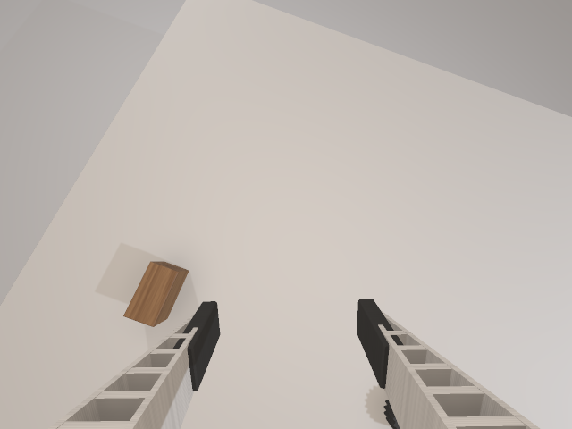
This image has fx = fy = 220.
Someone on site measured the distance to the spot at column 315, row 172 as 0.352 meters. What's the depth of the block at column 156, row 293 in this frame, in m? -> about 0.26 meters
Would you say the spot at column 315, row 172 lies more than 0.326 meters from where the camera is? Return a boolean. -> true
